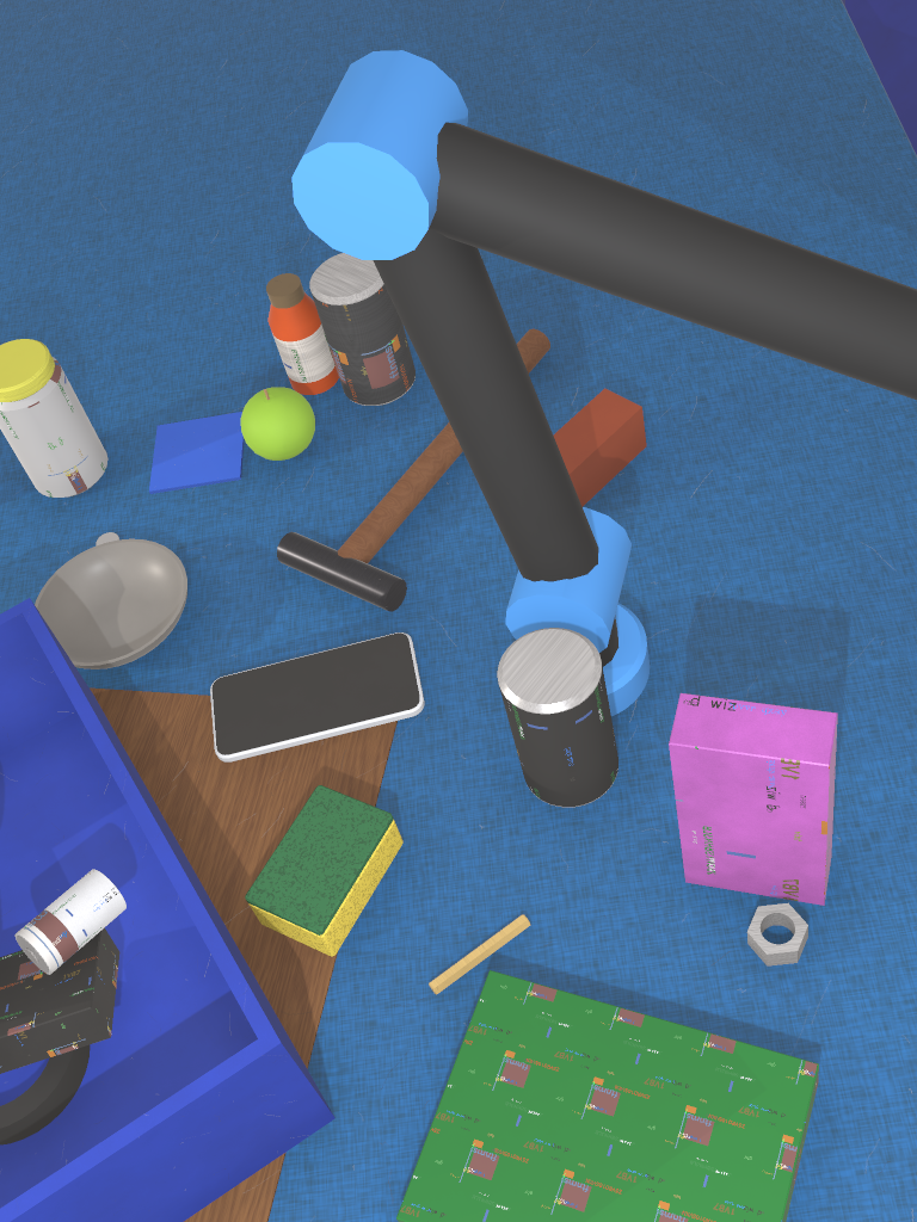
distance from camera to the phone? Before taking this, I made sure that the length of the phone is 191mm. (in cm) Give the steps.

True size ~ 19.1 cm, as given
Edges: (212, 722), (418, 671)
Size in the image = sqrt((418 - 212)**2 + (722 - 671)**2) = 212 px
Focal length ~ 1440 px
Depth = focal length * true size / size in the image = 1440 * 19.1 / 212 = 129.7 cm
